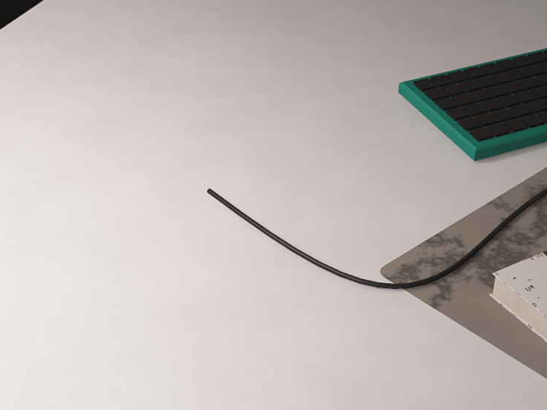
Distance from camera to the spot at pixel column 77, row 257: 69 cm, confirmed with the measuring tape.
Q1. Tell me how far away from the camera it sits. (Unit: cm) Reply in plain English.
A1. That's given as 69 cm.

